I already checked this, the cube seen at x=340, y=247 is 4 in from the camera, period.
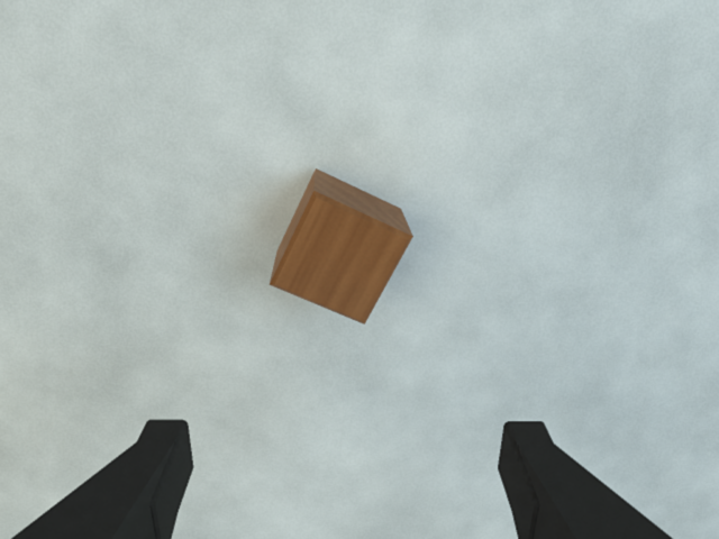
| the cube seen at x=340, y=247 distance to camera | 4 in |
